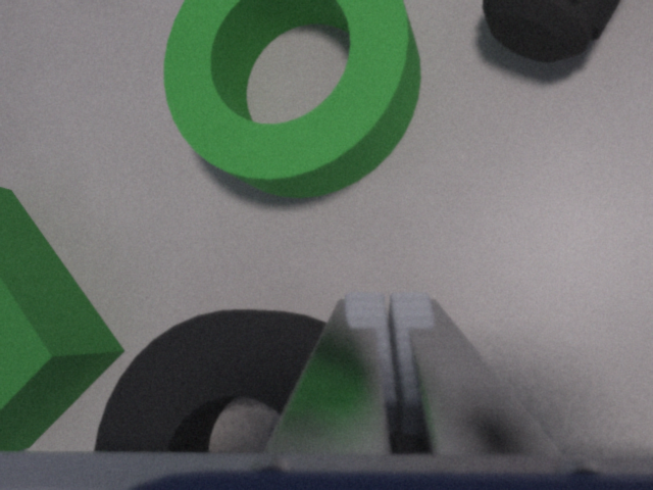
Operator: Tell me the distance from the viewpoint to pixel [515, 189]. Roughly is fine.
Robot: 5 inches.
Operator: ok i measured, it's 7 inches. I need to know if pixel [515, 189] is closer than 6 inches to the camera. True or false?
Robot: False.
